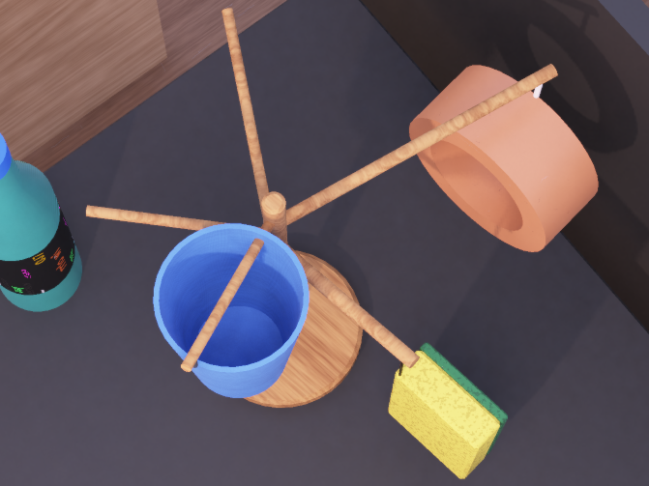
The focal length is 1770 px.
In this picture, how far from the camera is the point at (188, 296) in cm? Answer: ~102.3 centimeters
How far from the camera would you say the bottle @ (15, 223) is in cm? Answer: ~108.1 centimeters
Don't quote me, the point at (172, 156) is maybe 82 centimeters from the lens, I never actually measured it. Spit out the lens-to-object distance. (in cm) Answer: ~126.6 centimeters
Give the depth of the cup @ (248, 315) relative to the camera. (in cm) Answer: ~107.3 centimeters
